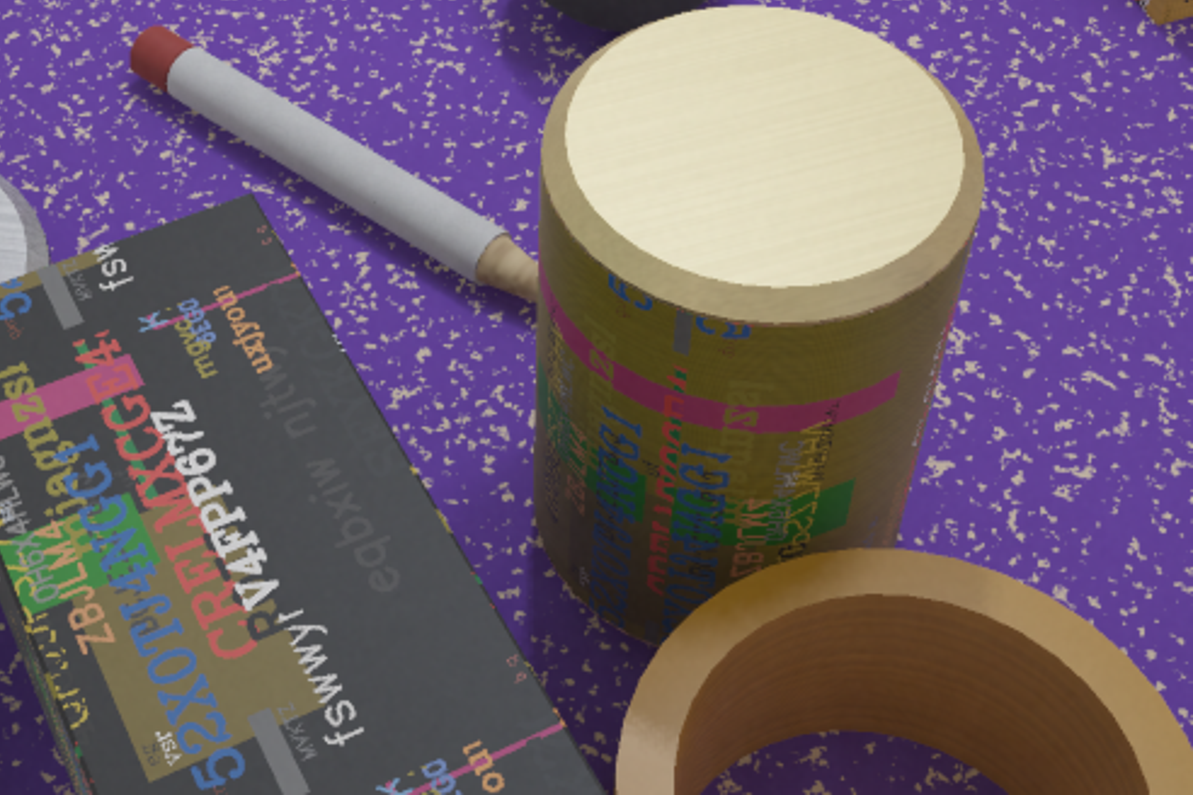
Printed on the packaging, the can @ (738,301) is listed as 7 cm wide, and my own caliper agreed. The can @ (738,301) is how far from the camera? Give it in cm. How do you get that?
True size ~ 7.0 cm (given)
Edge pixels: (536, 322), (948, 331)
Apparent size = sqrt((948 - 536)**2 + (331 - 322)**2) = 412 px
Focal length ~ 2060 px
Depth = focal length * true size / apparent size = 2060 * 7.0 / 412 = 35.0 cm
